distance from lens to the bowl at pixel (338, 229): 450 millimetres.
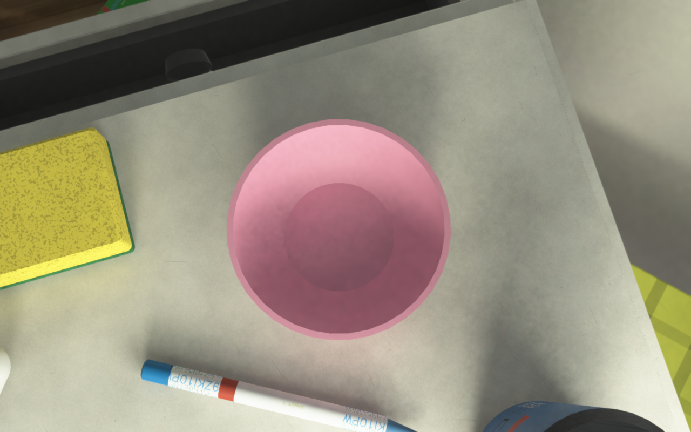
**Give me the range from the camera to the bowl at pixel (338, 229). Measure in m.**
0.45 m

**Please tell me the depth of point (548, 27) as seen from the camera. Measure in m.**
0.908 m

